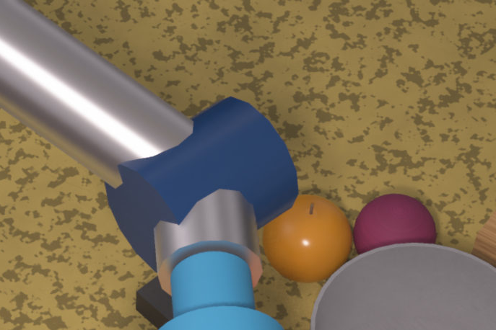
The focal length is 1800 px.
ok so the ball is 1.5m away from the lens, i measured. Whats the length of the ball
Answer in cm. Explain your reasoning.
Depth: about 150.0 cm (given)
Endpoints: (354, 227), (431, 216)
Size in the image = sqrt((431 - 354)^2 + (227 - 216)^2) = 78 px
Actual size = depth * size in the image / focal length = 150.0 * 78 / 1800 = 6.5 cm
